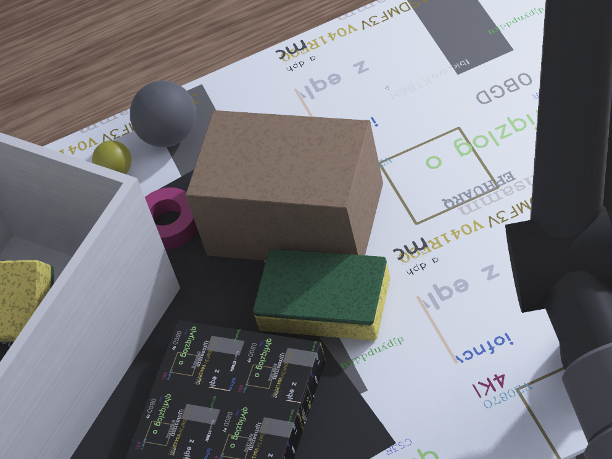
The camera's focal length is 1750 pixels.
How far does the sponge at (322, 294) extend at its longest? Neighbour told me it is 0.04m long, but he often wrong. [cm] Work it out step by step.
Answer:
Depth ≈ 160.1 cm
Endpoints: (258, 288), (385, 299)
Size in pixels = sqrt((385 - 258)^2 + (299 - 288)^2) = 127 px
Physical size = depth * size in pixels / focal length = 160.1 * 127 / 1750 = 11.6 cm
